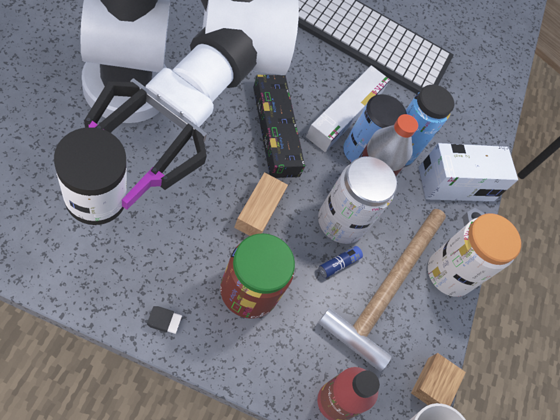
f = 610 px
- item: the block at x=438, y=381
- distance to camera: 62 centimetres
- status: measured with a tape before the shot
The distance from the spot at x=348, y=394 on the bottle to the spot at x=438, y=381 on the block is 13 centimetres.
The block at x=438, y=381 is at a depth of 62 centimetres.
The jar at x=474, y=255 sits 62 centimetres from the camera.
